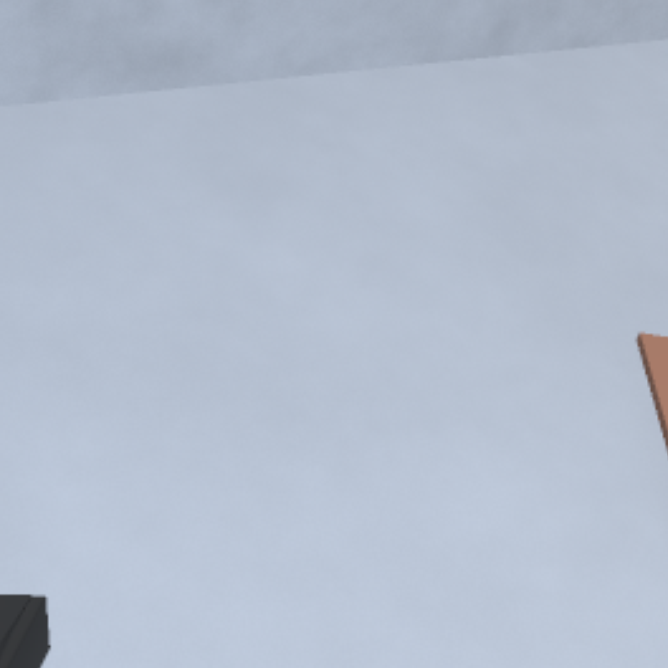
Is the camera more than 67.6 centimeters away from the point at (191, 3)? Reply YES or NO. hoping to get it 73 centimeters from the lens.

NO

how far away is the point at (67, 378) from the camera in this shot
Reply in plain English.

The range from the camera to the point at (67, 378) is 29.6 centimeters.

